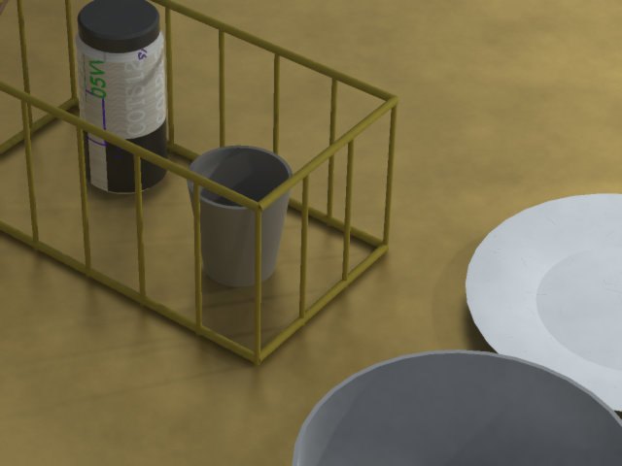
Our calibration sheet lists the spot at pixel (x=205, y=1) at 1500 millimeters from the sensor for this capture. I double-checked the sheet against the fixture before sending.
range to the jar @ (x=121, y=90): 1239 millimeters
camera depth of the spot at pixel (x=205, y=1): 1500 millimeters
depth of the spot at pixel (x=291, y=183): 1108 millimeters
